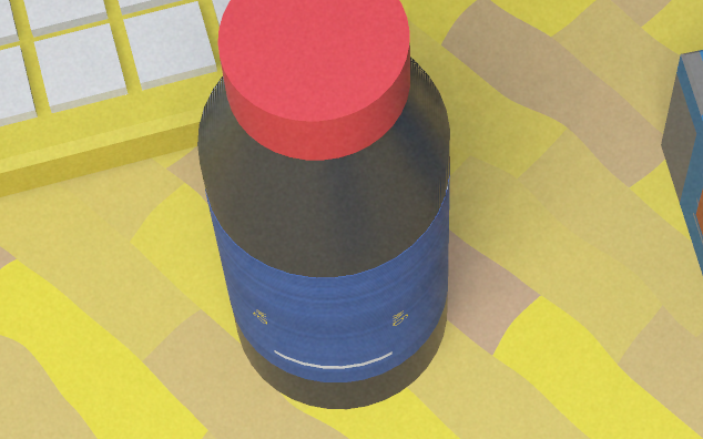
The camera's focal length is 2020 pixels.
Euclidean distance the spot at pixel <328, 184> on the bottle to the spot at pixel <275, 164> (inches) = 0.4
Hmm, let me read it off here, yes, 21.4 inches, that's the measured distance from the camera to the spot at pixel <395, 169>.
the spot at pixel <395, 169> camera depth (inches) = 21.4
